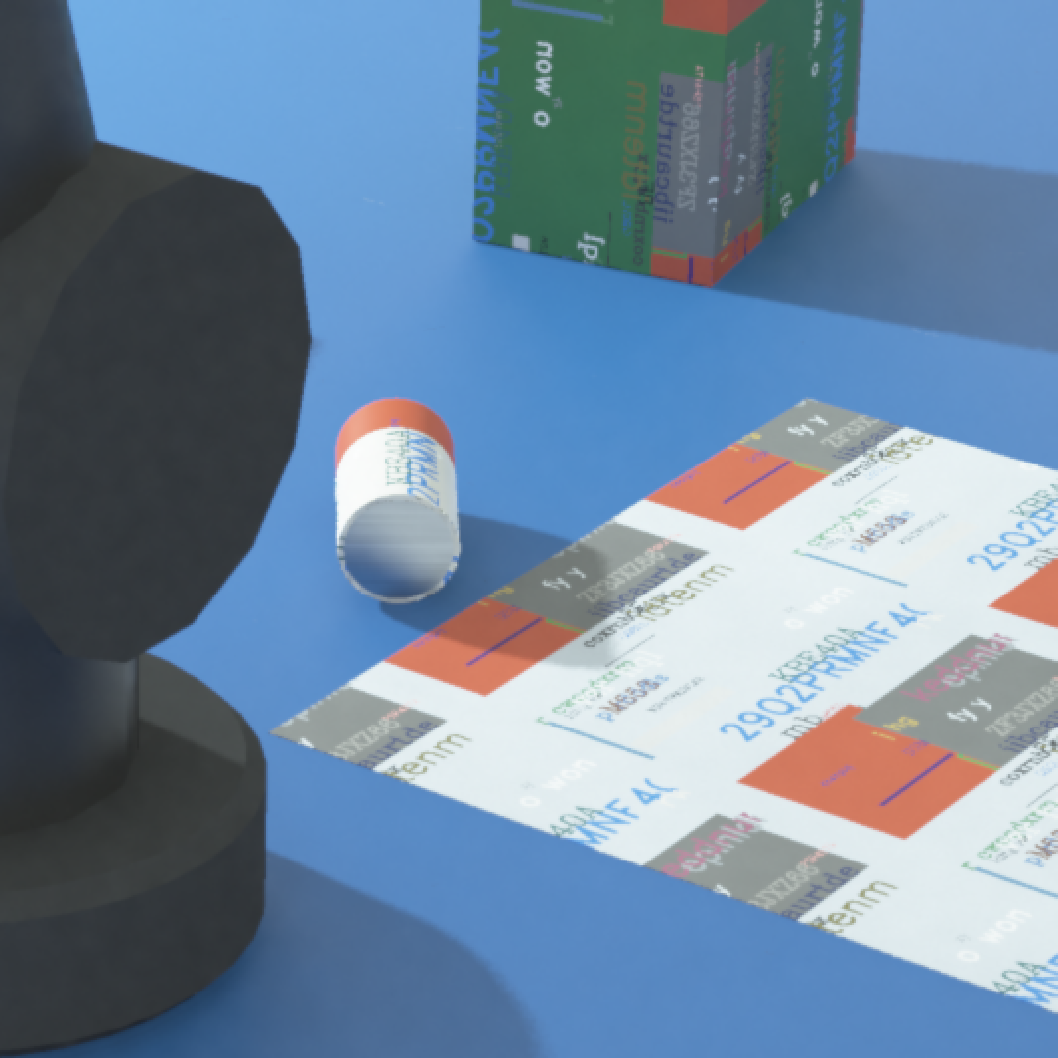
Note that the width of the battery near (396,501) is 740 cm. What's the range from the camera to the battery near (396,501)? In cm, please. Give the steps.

740 cm can't be right, so I'll go by the picture.
Actual span ≈ 2.5 cm
Opposite edges: (339, 502), (456, 499)
Span in the image = √((456 - 339)² + (502 - 499)²) = 117 px
Focal length ≈ 5500 px
Depth = focal length · actual span / span in the image = 5500 · 2.5 / 117 = 117.5 cm
